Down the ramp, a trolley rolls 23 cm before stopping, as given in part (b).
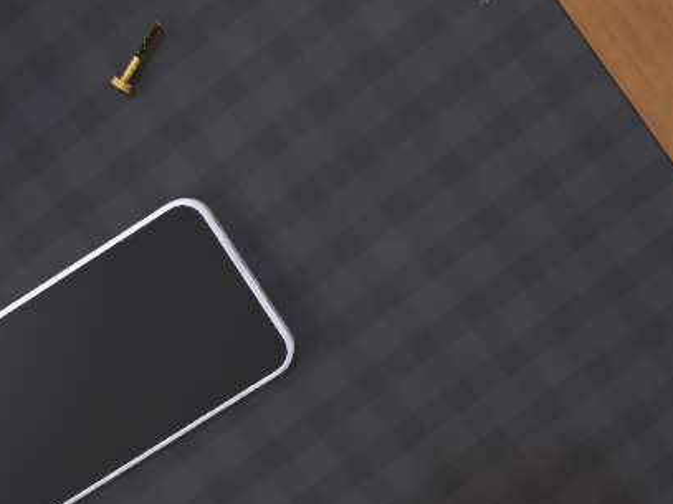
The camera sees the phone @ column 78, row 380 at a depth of 25.4 cm.
